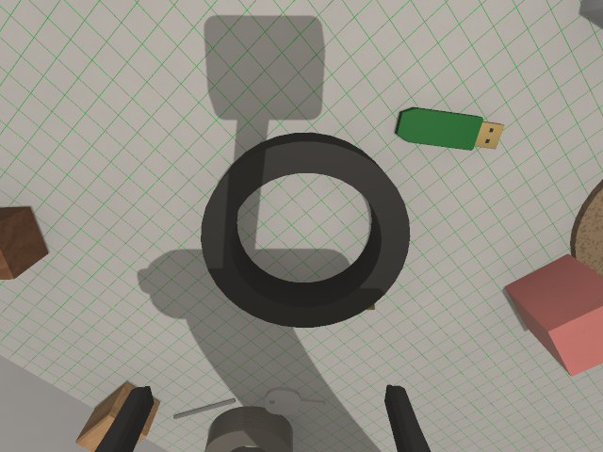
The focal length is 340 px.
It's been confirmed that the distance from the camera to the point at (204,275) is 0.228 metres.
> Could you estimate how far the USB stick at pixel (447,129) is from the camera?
0.183 metres
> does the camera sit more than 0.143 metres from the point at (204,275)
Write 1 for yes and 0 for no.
1
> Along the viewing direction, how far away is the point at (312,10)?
0.166 metres
